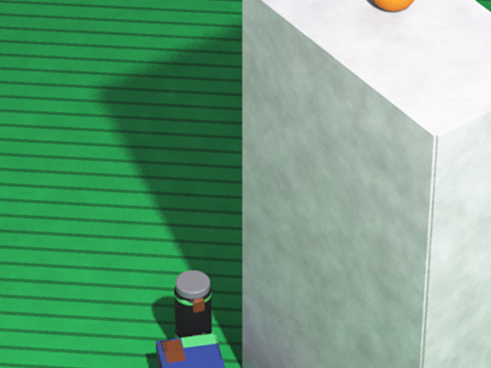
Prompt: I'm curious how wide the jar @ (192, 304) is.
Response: Approximately 0.06 metres

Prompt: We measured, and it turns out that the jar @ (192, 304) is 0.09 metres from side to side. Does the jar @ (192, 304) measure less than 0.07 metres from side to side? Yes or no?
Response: No

